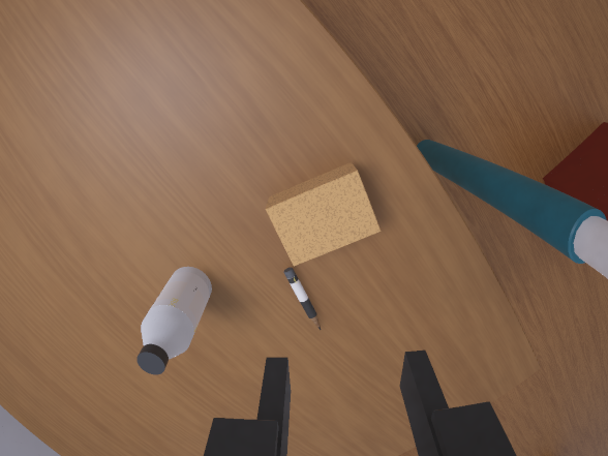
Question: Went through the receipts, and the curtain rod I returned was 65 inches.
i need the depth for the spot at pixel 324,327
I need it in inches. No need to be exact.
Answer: 19 inches.

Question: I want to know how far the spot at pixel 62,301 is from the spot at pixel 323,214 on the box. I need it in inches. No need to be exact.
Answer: 17 inches.

